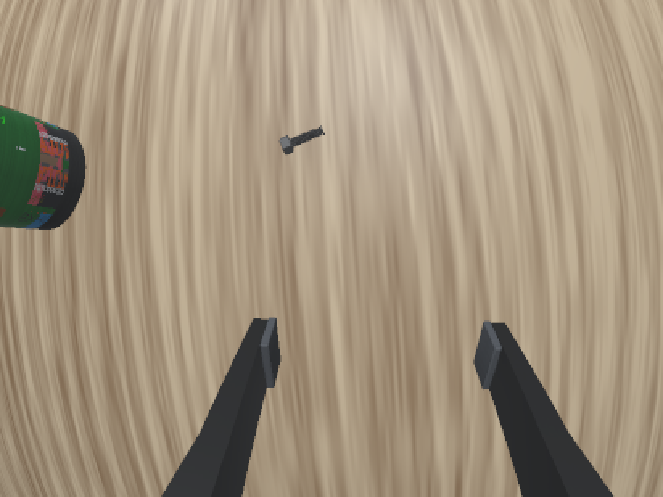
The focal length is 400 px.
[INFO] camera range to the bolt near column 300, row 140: 0.175 metres
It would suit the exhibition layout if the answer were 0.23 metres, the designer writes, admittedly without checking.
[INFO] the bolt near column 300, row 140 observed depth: 0.175 metres
